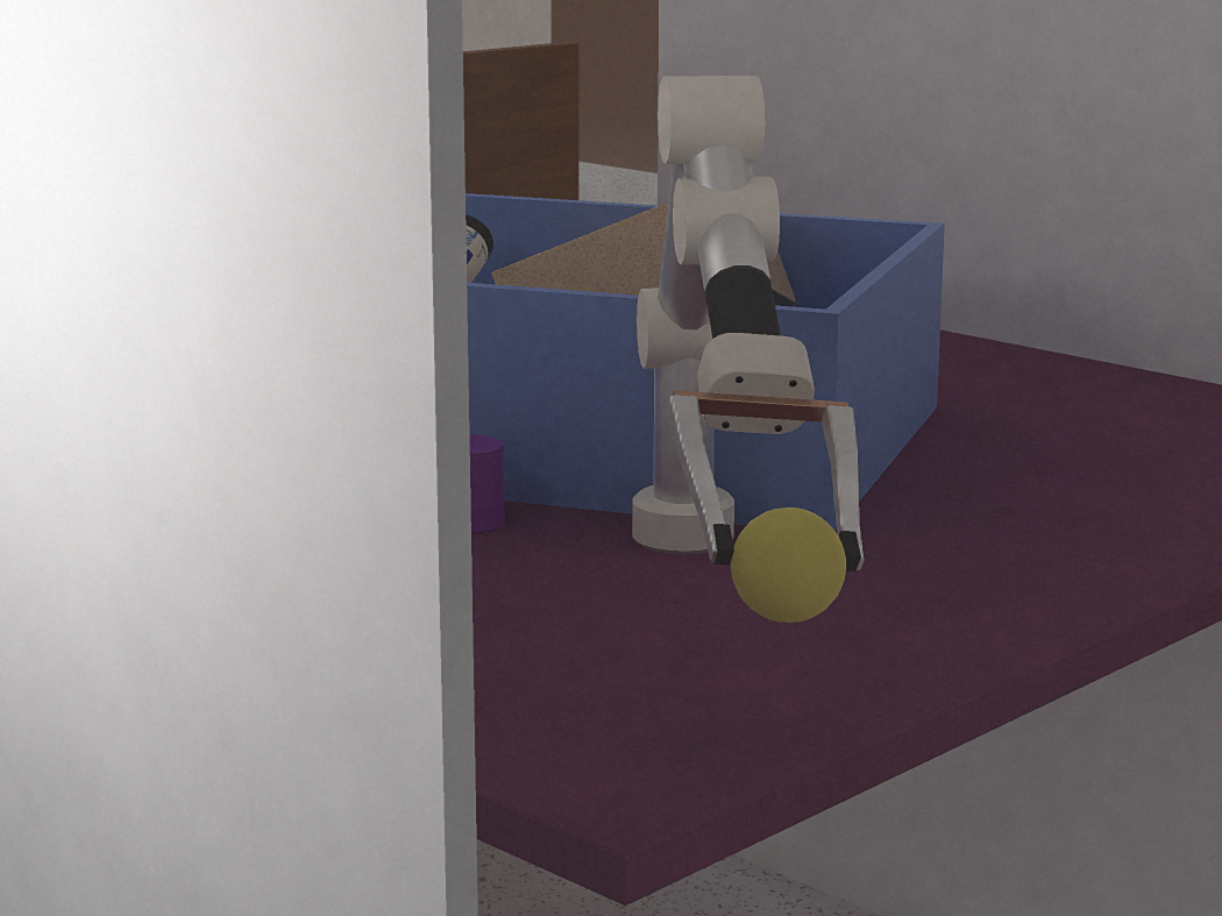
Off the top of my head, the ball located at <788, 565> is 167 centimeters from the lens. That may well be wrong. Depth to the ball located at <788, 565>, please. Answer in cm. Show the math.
Actual size ≈ 6.5 cm
Endpoints: (731, 565), (845, 565)
Apparent size = 845 − 731 = 114 px
Focal length ≈ 2280 px
Depth = focal length × actual size / apparent size = 2280 × 6.5 / 114 = 130.0 cm
